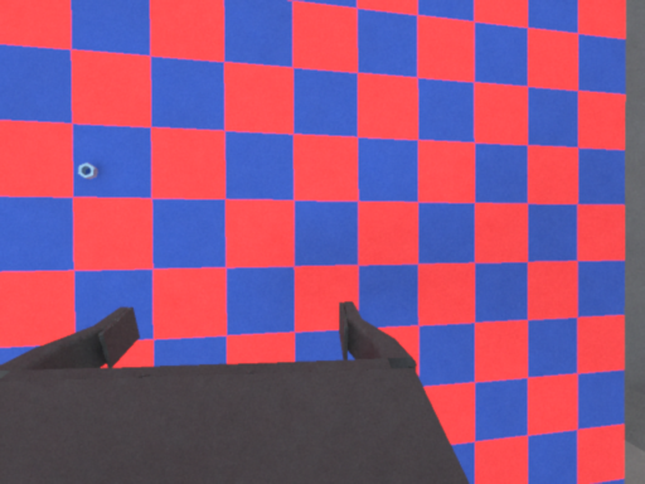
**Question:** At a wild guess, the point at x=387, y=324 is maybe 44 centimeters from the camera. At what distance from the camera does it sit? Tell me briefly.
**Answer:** The range from the camera to the point at x=387, y=324 is 25 centimeters.

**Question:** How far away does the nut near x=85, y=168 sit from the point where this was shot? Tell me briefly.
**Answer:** Measured from the camera, the nut near x=85, y=168 is 21 centimeters away.

